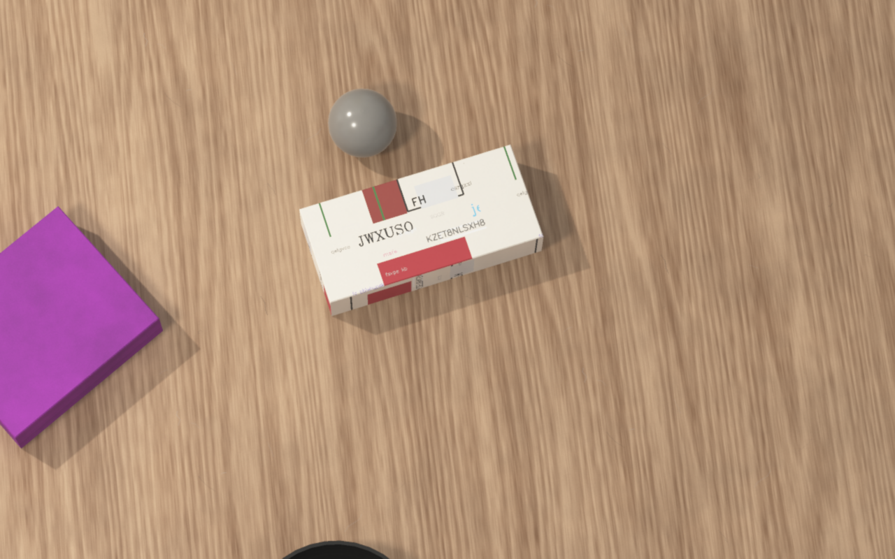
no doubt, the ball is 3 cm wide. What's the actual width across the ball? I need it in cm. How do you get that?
True span = 3.0 cm, as given
So the width is 3.0 cm.
